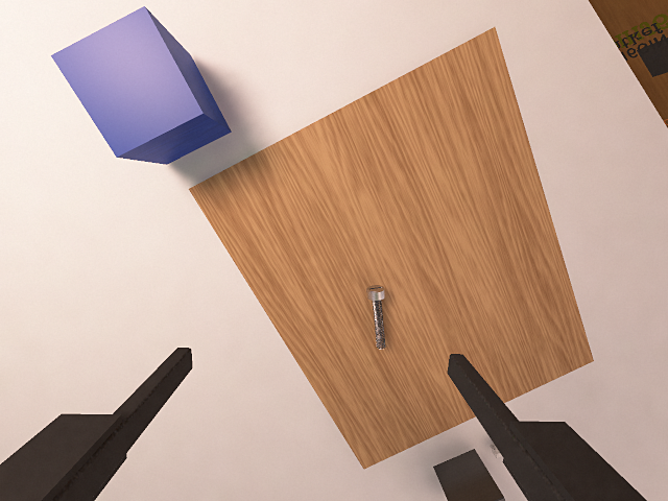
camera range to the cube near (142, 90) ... 14.4 centimetres
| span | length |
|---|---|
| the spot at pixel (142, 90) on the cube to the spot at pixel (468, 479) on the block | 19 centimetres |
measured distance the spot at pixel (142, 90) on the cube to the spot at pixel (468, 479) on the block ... 19 centimetres
